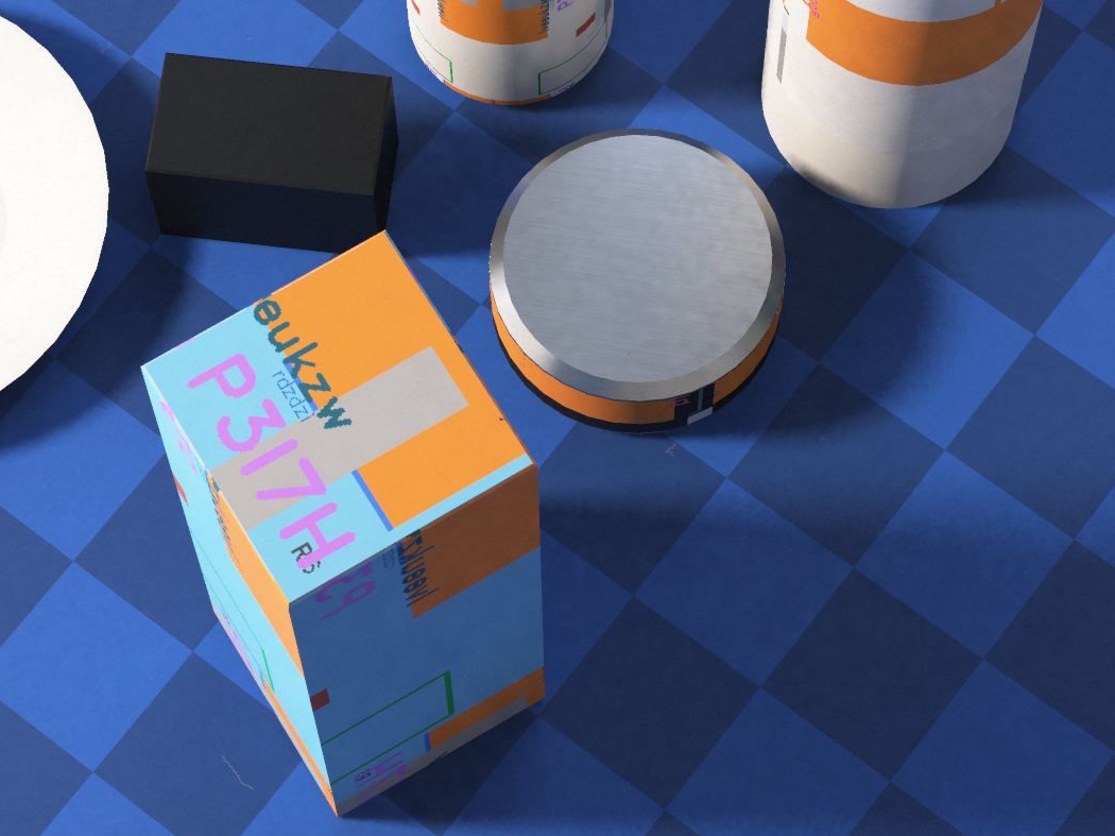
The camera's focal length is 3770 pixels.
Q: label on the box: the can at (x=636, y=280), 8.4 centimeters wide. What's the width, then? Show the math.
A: Physical span = 8.4 cm (given)
Answer: 8.4 cm
